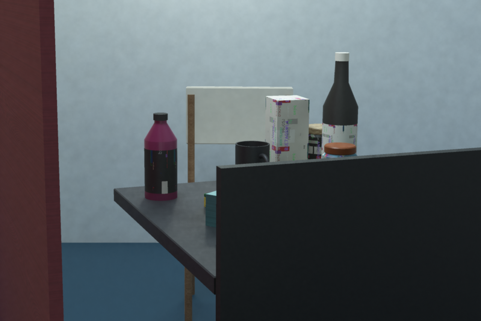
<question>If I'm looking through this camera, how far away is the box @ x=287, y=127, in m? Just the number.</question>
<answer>1.93</answer>
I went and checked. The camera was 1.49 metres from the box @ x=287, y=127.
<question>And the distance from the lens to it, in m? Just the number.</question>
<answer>1.49</answer>
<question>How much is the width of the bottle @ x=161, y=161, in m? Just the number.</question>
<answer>0.05</answer>
